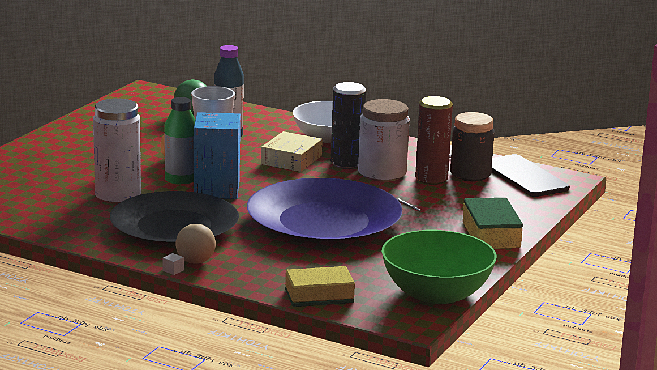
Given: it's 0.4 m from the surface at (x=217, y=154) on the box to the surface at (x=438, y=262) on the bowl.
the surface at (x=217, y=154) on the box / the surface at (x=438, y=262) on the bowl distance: 0.4 m
